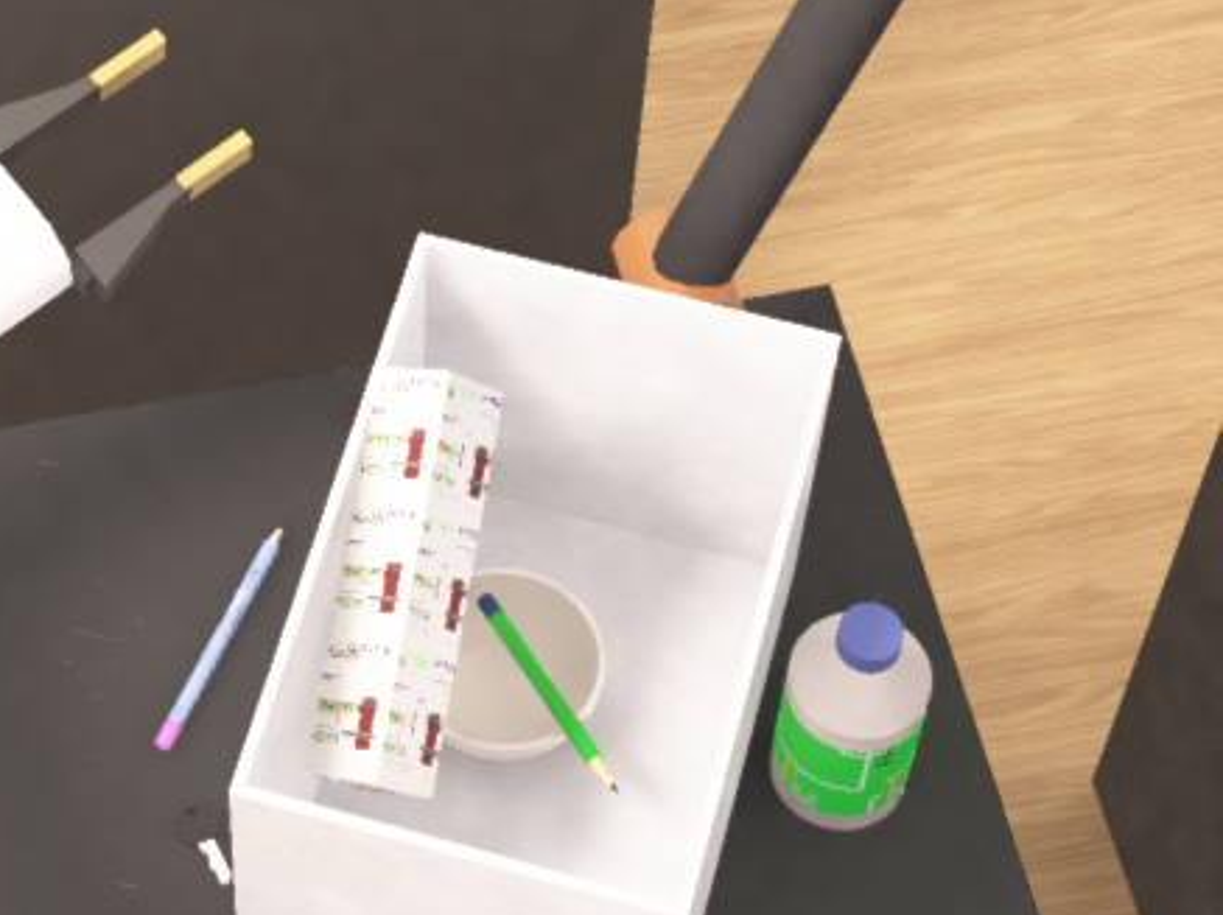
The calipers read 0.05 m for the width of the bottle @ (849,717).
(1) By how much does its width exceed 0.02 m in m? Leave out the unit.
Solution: 0.03
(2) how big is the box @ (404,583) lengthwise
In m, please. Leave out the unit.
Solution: 0.14
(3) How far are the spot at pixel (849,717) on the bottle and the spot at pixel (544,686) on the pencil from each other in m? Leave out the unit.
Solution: 0.12
